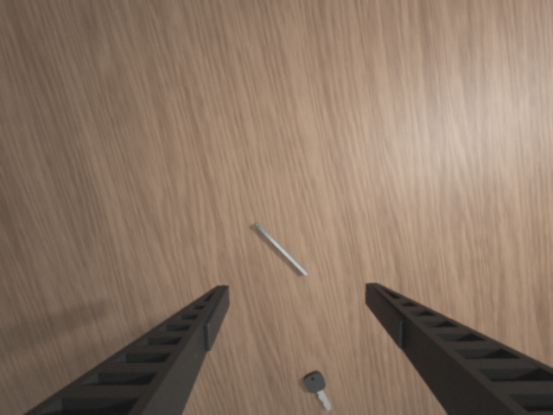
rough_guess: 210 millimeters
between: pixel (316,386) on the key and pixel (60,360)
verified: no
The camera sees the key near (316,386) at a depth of 211 millimeters.
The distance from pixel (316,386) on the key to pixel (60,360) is 279 millimeters.
